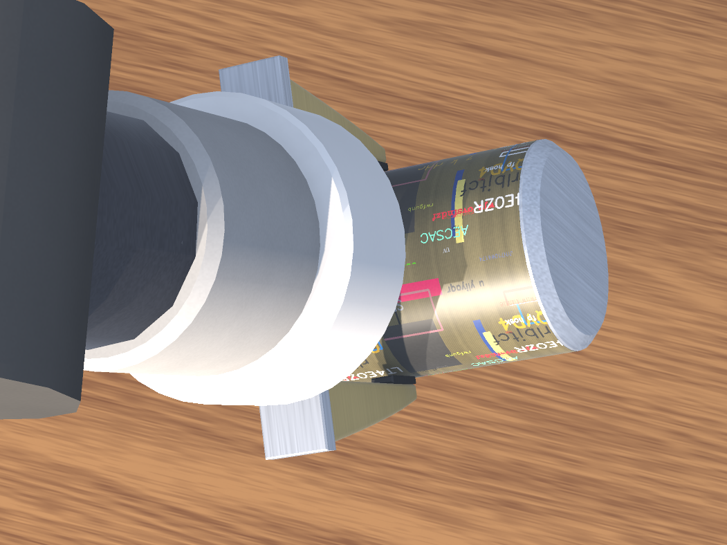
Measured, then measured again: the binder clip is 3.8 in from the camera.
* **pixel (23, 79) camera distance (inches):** 18.1
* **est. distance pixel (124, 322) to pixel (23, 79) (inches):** 3.4
